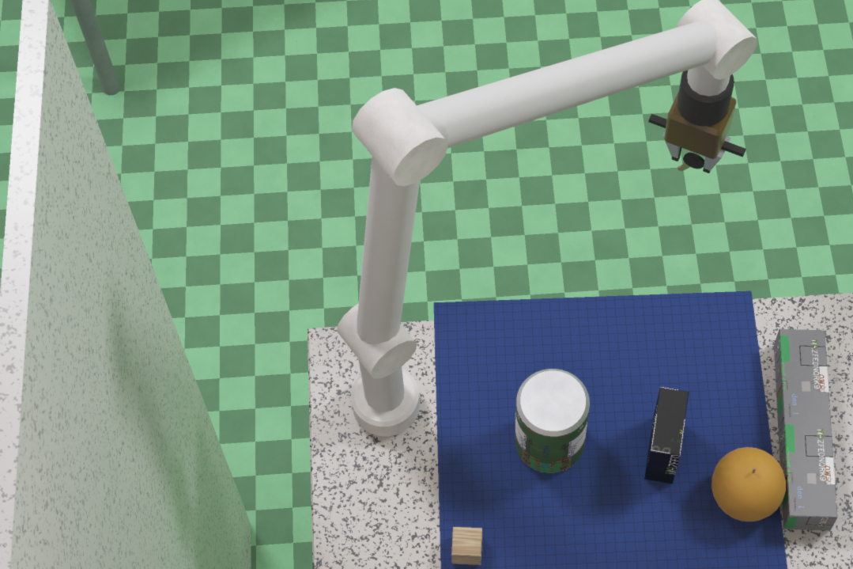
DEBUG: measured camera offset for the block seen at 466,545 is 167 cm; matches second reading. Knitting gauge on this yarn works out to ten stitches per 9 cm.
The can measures 7 cm across.
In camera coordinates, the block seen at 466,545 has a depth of 167 cm.
